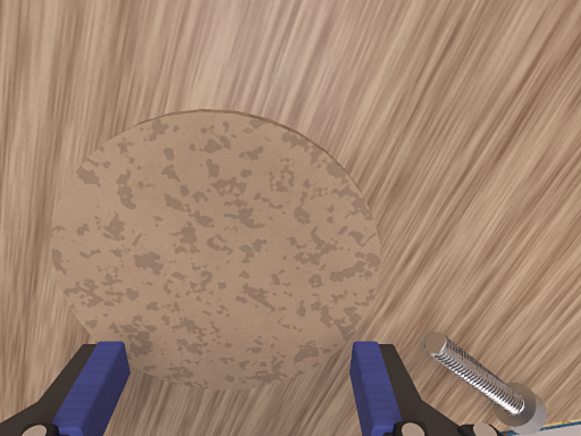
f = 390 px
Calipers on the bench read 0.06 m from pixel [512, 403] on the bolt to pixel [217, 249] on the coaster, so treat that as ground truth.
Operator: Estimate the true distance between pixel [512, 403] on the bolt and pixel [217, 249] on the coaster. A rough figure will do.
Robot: 0.06 m
